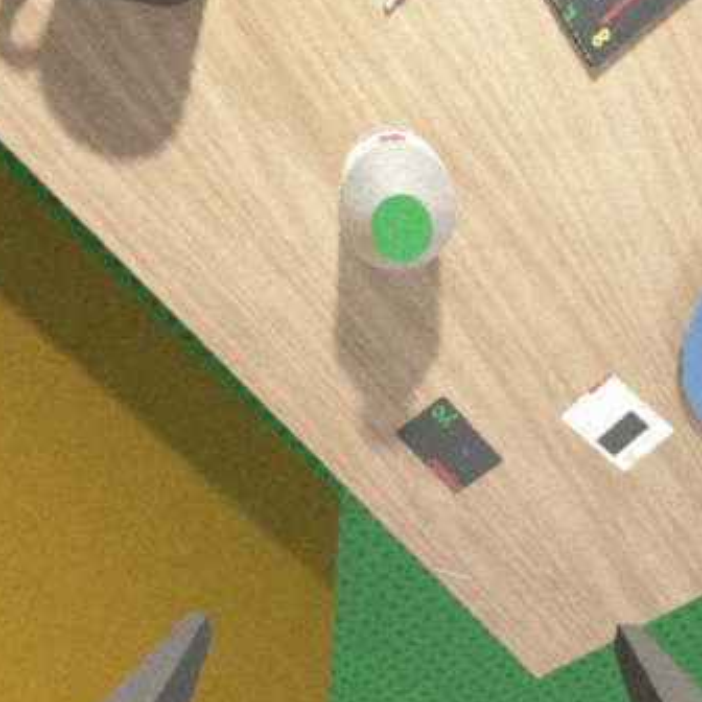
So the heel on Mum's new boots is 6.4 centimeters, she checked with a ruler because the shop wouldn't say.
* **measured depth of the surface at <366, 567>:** 140.6 centimeters
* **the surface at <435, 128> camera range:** 45.6 centimeters
